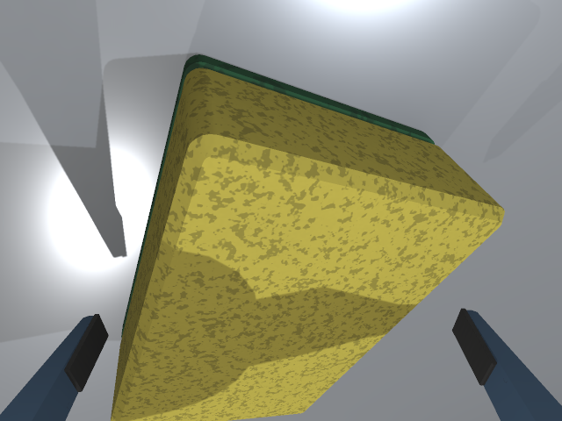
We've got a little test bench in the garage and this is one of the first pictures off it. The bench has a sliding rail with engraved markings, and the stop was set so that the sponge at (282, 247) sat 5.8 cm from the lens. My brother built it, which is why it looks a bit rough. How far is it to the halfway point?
2.9 cm
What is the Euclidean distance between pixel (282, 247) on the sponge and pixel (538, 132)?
9 cm
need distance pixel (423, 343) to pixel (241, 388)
13.4 cm
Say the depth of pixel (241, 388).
9.4 cm
